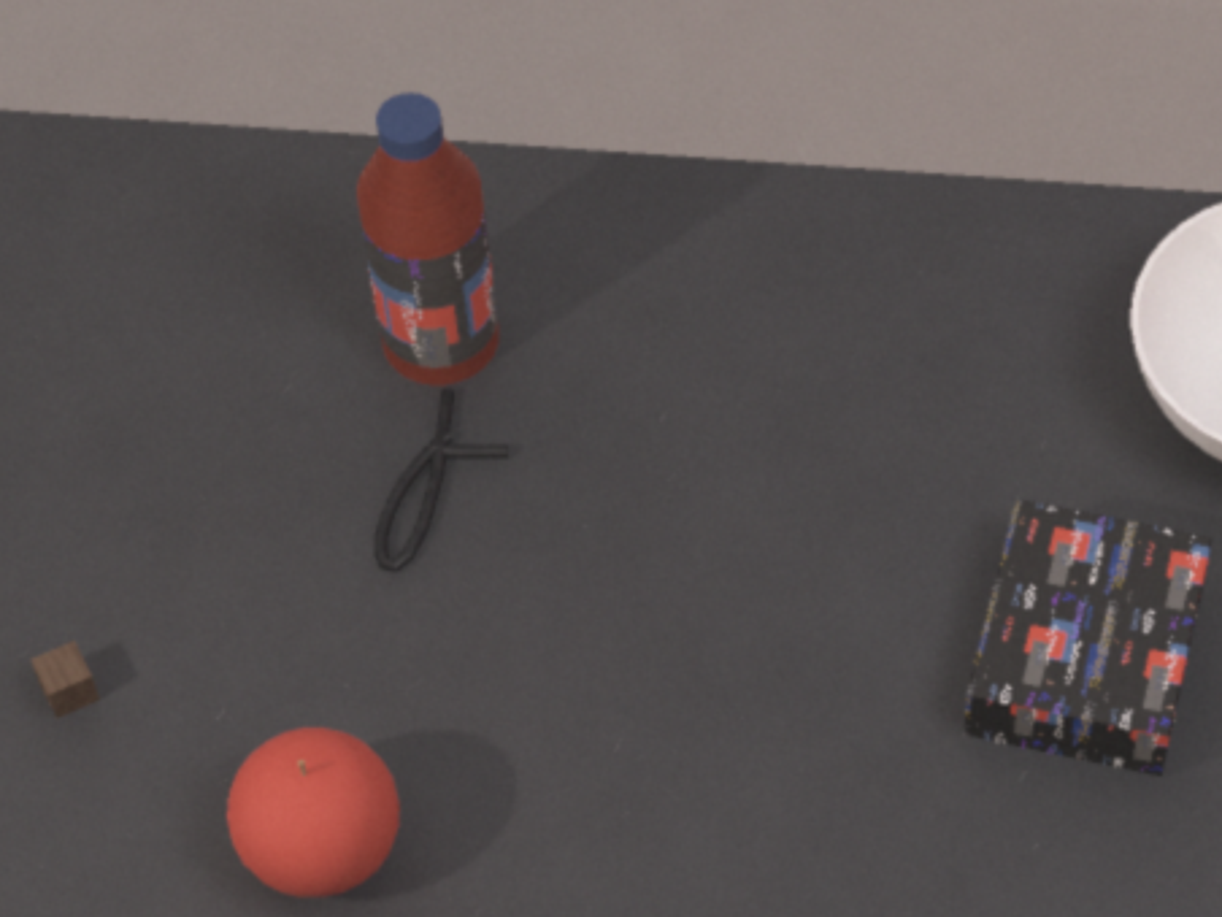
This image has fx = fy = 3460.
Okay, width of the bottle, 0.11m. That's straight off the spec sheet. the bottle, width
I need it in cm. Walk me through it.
Physical size = 11.0 cm (from the question)
There's nothing to calculate: the width is 11.0 cm.
